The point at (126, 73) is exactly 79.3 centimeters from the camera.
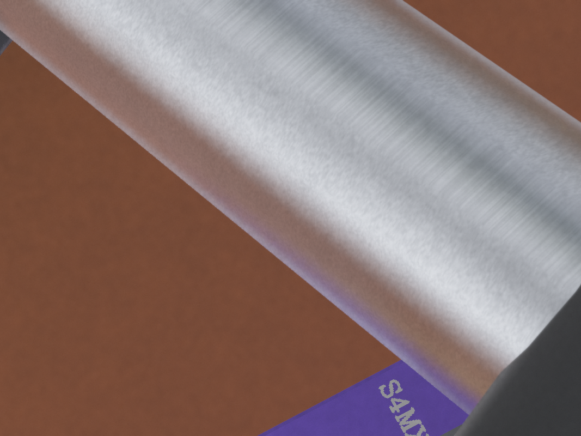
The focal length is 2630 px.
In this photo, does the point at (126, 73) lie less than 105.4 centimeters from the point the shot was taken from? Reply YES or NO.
YES
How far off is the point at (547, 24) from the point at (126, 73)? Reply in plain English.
The Euclidean distance from the point at (126, 73) to the point at (547, 24) measures 133.2 centimeters.
